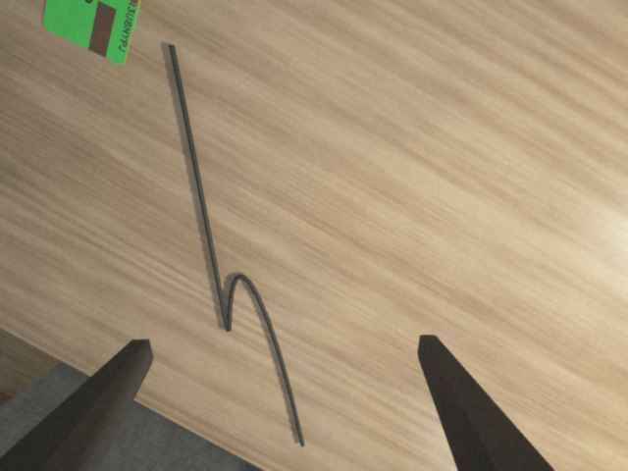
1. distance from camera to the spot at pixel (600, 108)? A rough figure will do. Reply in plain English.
18 centimeters from the camera.
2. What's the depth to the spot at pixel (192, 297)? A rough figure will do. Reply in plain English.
The camera is 24 centimeters from the spot at pixel (192, 297).
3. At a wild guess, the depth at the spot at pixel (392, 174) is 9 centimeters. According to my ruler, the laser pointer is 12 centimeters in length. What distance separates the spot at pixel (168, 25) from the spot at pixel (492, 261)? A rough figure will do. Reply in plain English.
I get 24 centimeters.
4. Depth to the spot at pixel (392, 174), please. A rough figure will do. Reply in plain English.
20 centimeters or so.
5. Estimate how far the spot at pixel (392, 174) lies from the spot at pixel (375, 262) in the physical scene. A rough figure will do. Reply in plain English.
Looks like 6 centimeters.
